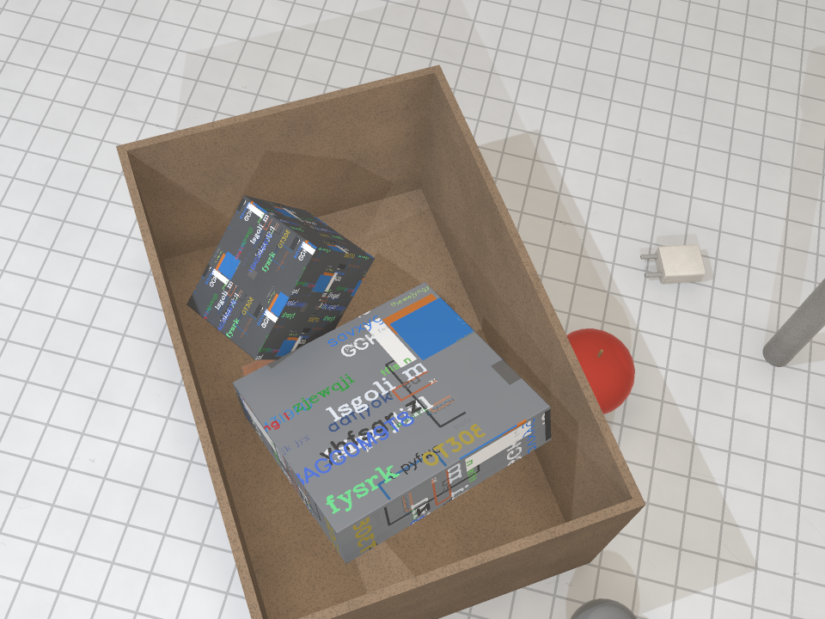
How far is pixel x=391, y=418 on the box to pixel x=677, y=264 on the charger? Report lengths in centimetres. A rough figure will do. 36 centimetres.
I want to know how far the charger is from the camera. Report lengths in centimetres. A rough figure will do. 92 centimetres.
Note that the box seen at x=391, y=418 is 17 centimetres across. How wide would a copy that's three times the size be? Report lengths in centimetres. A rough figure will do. 51 centimetres.
